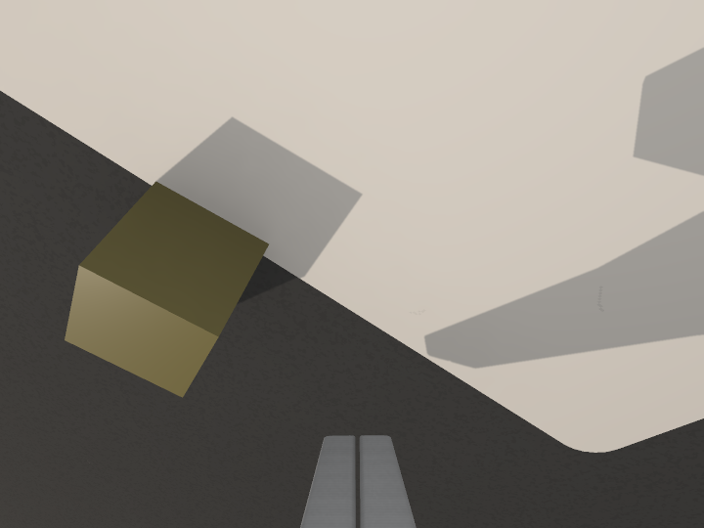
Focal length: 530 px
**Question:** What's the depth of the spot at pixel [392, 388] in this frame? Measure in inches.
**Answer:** 5.3

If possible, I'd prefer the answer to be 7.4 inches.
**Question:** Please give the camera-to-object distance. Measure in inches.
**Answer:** 5.3

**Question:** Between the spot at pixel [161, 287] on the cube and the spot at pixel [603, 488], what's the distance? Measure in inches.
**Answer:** 5

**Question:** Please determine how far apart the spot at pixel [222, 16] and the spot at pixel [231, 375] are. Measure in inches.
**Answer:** 3.9

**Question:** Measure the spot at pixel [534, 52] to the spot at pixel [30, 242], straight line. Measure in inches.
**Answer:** 4.8

